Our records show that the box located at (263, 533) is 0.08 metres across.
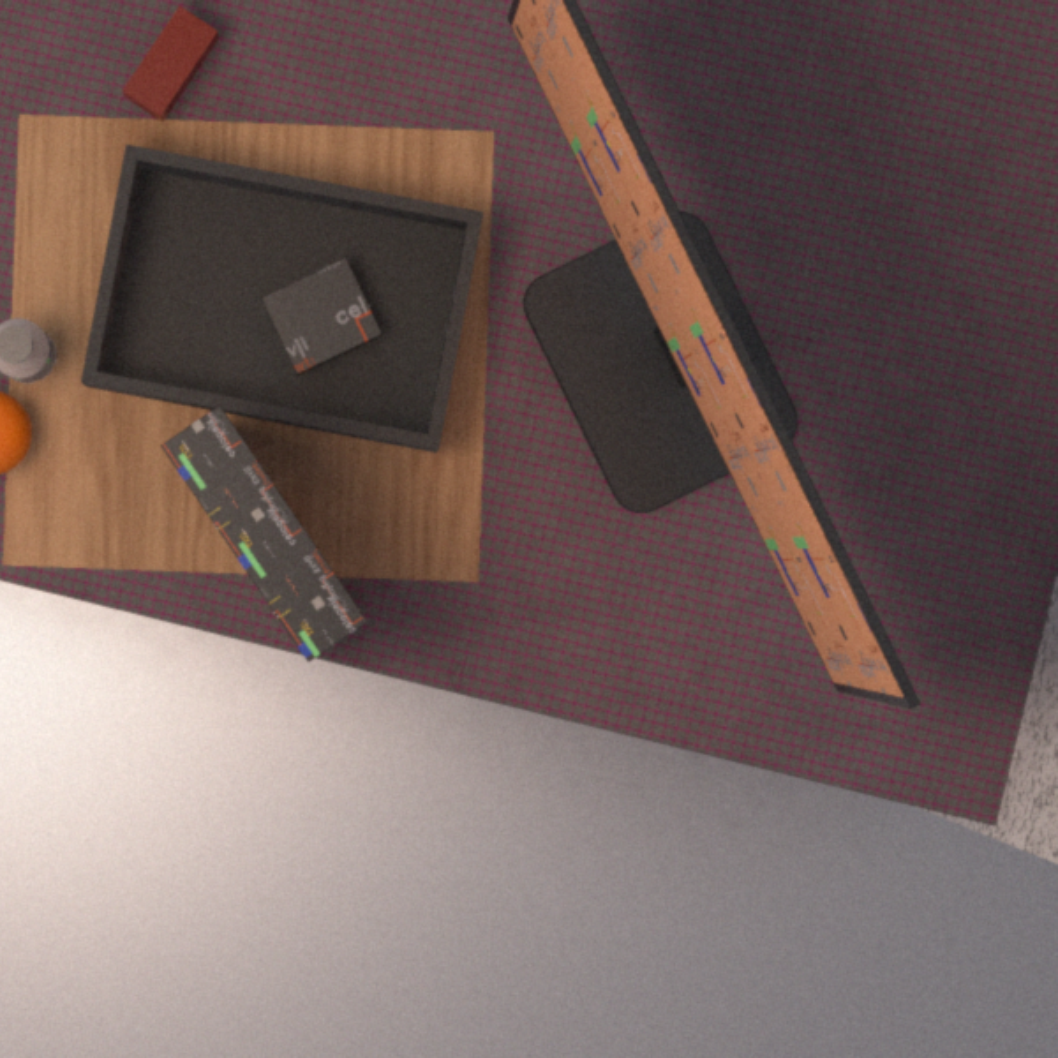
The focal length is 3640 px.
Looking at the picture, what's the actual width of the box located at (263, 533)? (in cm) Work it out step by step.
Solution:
Real size = 8.0 cm (as stated)
No estimate is needed, so the answer is 8.0 cm.
